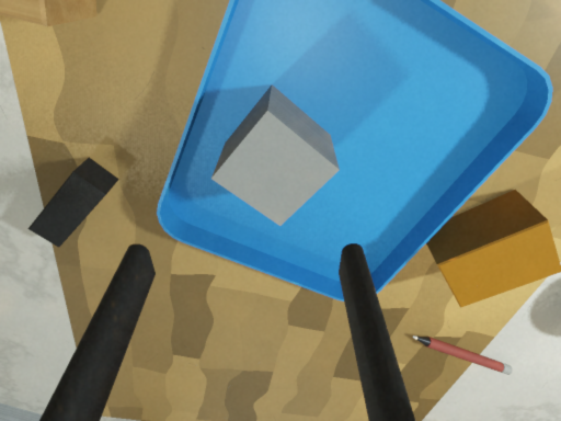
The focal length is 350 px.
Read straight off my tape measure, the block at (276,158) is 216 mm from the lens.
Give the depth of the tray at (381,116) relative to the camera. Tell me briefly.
That's 260 mm.
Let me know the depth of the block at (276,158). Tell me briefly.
216 mm, as you mentioned.
